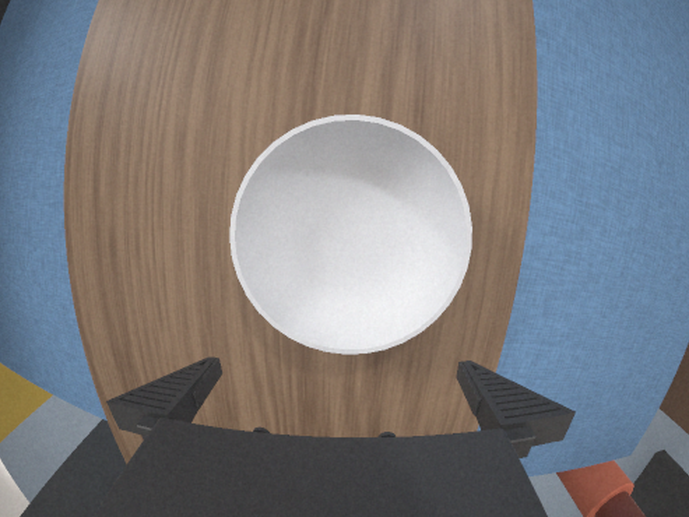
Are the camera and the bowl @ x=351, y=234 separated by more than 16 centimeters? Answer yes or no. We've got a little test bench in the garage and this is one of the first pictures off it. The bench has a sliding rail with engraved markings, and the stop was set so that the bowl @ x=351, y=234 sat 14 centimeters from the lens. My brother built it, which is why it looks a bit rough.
No.

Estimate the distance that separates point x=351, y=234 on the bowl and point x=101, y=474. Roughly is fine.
Approximately 50 centimeters.

